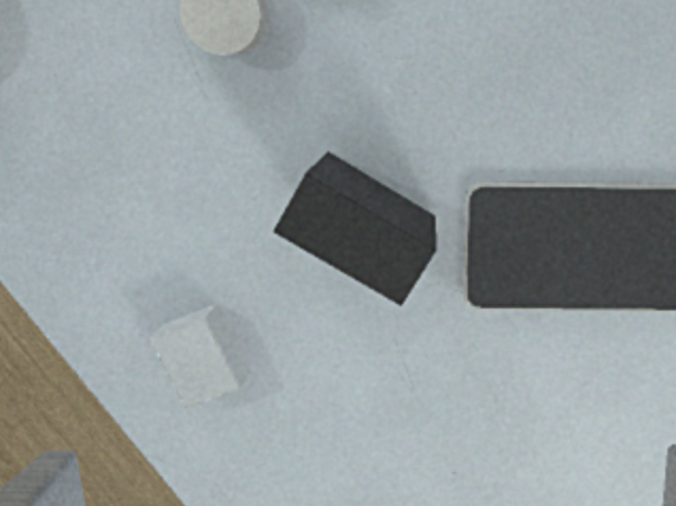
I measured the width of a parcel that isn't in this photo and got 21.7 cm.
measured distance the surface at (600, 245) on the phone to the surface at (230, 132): 20.2 cm.
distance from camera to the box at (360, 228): 34.4 cm.
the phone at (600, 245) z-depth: 40.5 cm.
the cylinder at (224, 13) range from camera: 38.4 cm.
